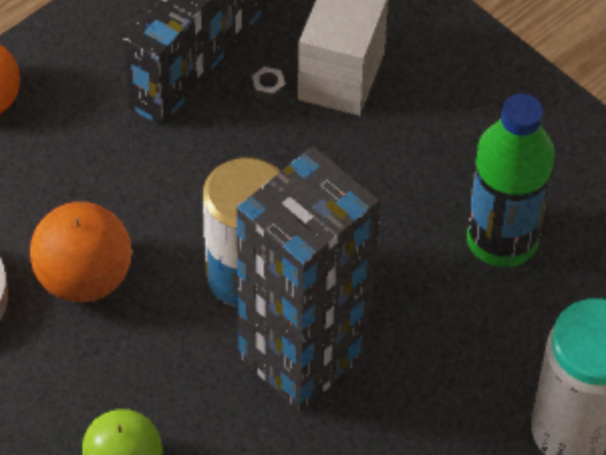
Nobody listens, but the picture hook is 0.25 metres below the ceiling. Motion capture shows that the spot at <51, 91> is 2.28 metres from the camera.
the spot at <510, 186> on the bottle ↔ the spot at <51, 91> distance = 0.51 metres
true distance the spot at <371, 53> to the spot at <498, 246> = 0.25 metres
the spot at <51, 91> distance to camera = 2.28 metres
